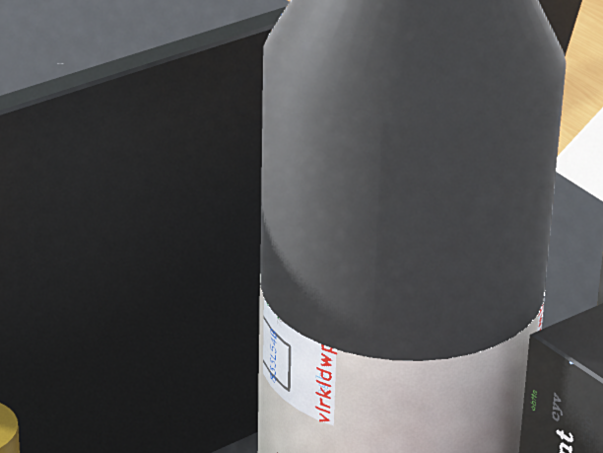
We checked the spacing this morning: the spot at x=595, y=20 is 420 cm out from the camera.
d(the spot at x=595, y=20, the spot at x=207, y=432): 320.6 cm
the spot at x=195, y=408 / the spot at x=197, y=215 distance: 14.2 cm
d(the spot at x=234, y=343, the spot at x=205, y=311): 4.2 cm
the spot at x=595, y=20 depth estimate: 420 cm
